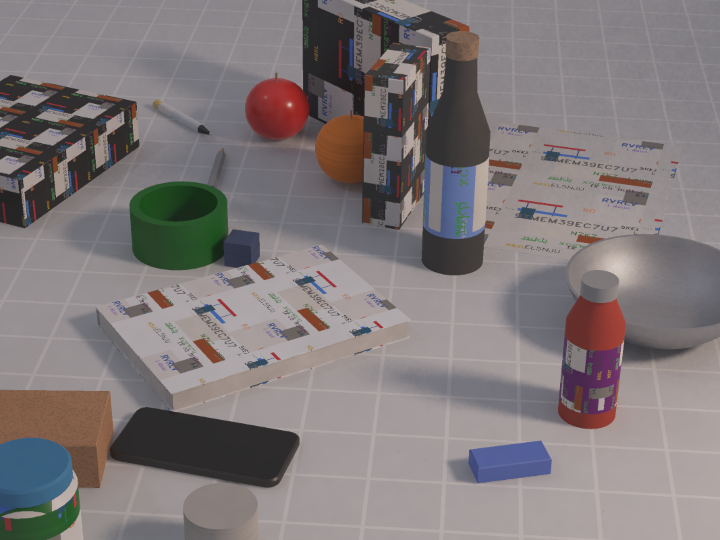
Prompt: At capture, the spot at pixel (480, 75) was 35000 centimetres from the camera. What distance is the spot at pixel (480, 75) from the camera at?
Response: Roughly 193.1 centimetres. The 35000 centimetres figure must have the wrong number or unit.

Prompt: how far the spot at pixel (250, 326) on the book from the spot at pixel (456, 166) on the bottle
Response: 24.4 centimetres

